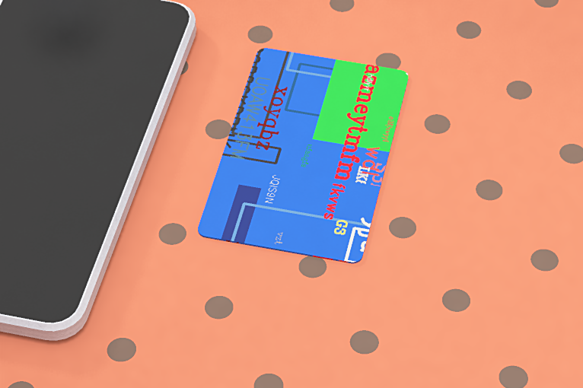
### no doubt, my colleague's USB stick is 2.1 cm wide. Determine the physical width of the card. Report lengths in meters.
roughly 0.054 m

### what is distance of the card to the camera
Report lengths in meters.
roughly 0.572 m

